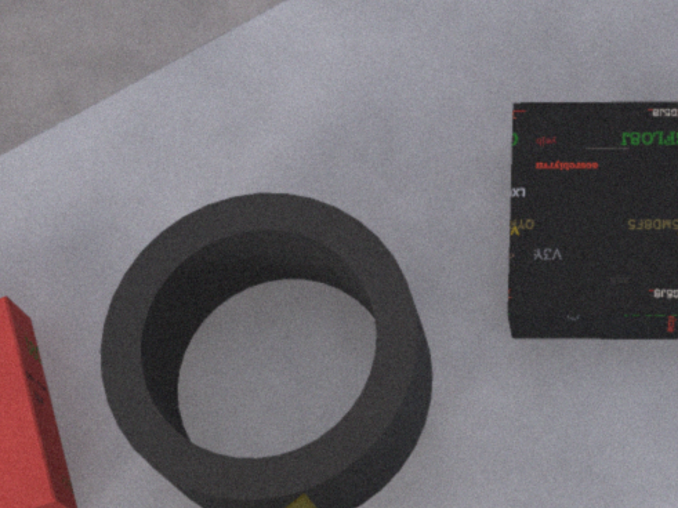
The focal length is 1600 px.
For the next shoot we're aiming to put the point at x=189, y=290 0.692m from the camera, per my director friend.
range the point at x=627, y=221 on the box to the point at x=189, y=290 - 0.149m
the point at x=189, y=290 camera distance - 0.544m
